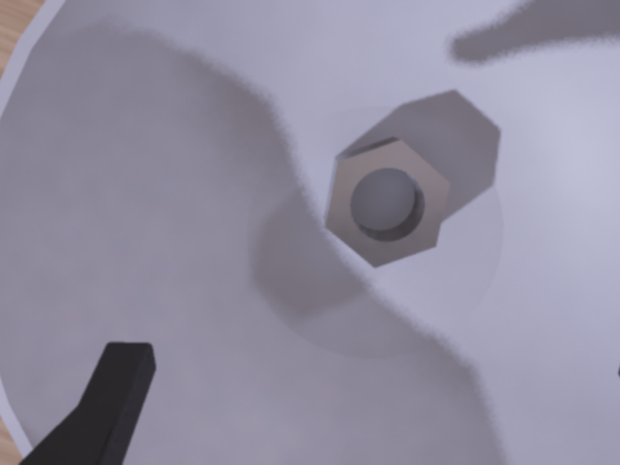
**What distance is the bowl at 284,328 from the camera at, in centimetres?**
20.7

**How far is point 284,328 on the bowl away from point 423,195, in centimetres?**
6.2

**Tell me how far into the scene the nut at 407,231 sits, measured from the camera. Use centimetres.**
18.7

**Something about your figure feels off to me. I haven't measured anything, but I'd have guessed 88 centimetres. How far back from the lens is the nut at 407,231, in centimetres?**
18.7

